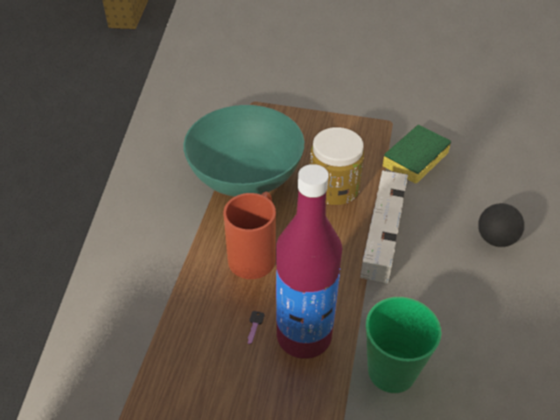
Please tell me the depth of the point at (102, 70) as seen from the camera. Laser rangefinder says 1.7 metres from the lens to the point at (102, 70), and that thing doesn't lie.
1.7 metres.
